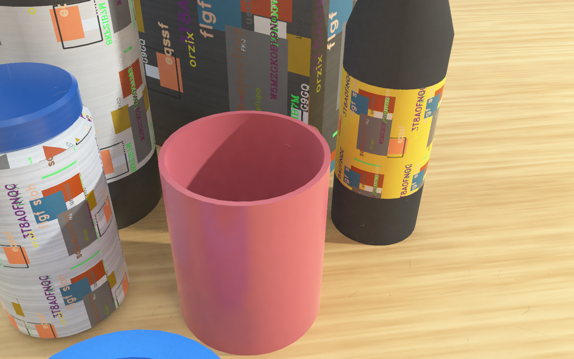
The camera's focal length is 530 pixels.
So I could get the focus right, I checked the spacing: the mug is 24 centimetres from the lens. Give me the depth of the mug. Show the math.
Distance = 24.0 cm (given)
So the depth is 24.0 cm.
